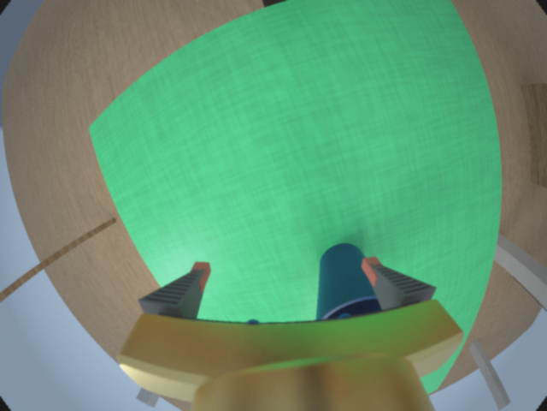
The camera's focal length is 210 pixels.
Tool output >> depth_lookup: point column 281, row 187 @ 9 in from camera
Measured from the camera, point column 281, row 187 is 9 in away.
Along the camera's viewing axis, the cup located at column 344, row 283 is 6 in out.
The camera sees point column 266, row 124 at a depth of 8 in.
